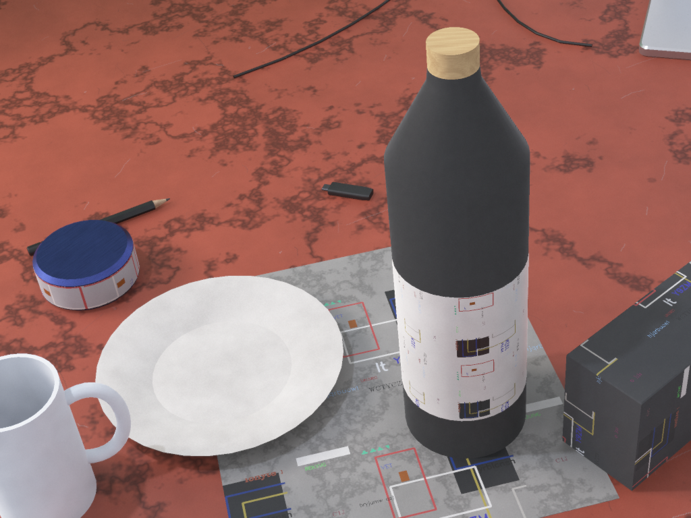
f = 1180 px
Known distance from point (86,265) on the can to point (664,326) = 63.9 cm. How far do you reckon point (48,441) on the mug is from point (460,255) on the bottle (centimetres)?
About 40.3 cm.
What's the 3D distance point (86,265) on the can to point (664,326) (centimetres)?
63.9 cm.
